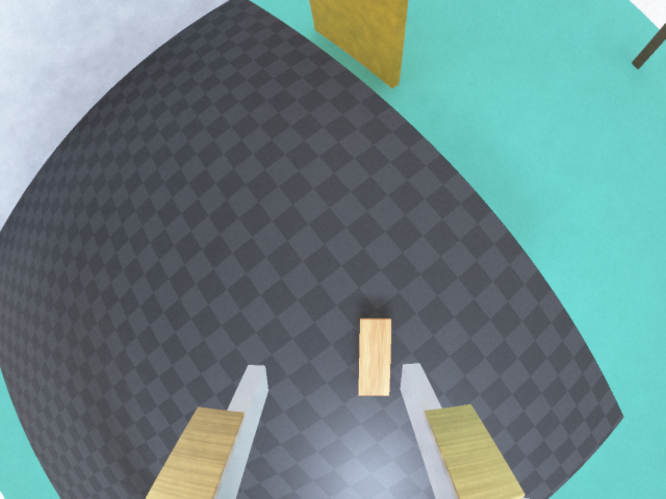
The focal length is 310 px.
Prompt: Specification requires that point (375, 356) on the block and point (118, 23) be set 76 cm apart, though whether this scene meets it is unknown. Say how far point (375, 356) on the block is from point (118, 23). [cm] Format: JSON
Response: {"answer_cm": 69.3}

